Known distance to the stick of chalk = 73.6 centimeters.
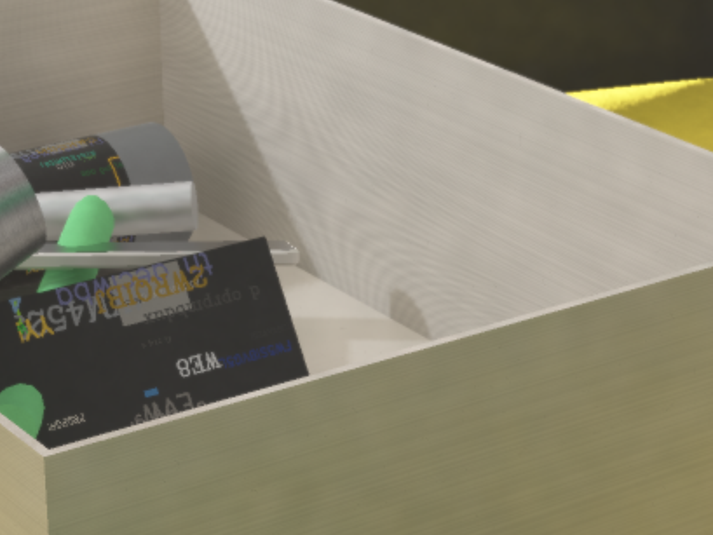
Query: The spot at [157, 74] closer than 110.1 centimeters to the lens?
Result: No.
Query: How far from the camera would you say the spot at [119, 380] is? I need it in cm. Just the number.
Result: 118.3
